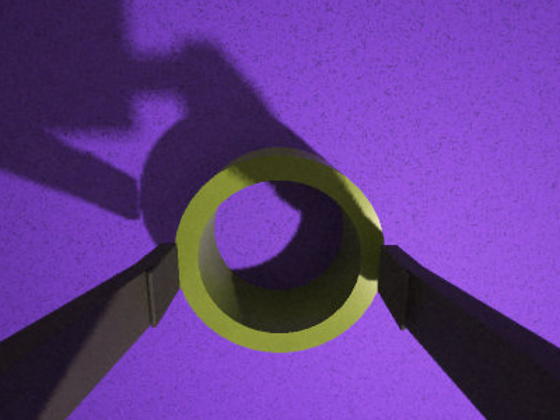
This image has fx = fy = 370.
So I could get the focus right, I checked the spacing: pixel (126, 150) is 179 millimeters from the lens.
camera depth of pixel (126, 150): 179 millimeters
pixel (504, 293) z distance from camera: 199 millimeters
